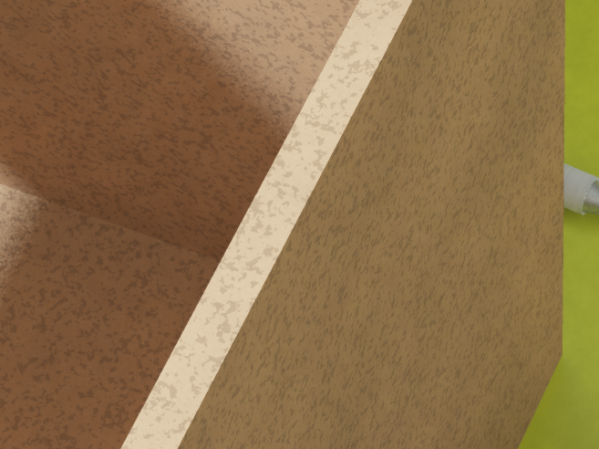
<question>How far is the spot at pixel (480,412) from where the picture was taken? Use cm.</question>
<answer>About 81.2 centimetres.</answer>
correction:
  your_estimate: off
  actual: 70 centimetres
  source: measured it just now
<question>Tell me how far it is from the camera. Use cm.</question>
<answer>70 centimetres.</answer>
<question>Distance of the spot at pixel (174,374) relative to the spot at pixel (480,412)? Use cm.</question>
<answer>About 17.5 centimetres.</answer>
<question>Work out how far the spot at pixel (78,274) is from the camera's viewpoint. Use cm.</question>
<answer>About 76.5 centimetres.</answer>
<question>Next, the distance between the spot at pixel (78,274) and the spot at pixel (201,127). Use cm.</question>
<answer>About 5.3 centimetres.</answer>
